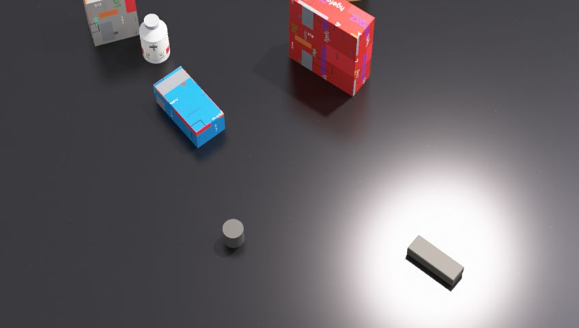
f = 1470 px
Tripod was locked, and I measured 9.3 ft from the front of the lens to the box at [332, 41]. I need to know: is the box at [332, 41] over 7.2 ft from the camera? Yep.
